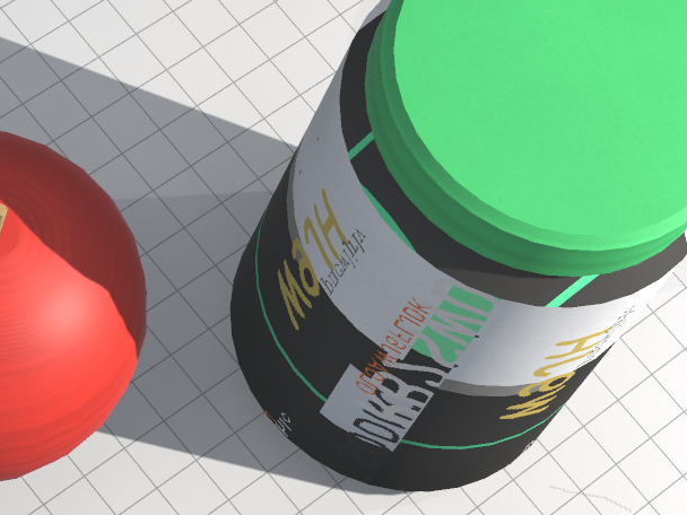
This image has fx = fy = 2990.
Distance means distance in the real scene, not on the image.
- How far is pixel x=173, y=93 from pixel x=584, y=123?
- 6 in
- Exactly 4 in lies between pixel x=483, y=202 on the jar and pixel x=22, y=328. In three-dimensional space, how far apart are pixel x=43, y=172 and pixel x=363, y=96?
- 3 in
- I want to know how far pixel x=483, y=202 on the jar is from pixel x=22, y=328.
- 4 in
